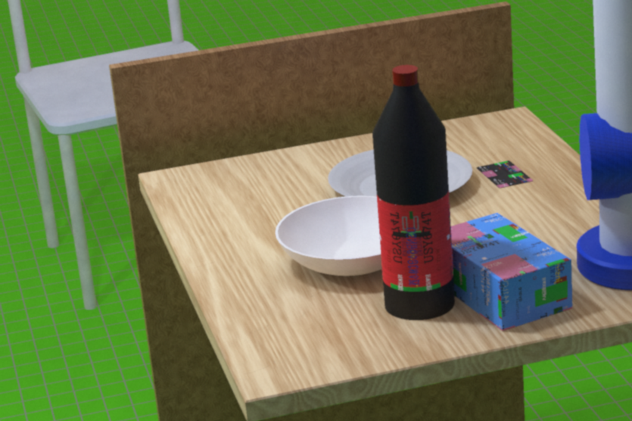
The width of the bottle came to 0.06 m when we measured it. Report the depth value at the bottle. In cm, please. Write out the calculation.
Actual size = 6.0 cm (given)
Opposite edges: (377, 194), (448, 190)
Size in the image = sqrt((448 - 377)^2 + (194 - 190)^2) = 71 px
Focal length: about 1730 px
Depth = focal length * actual size / size in the image = 1730 * 6.0 / 71 = 146.2 cm
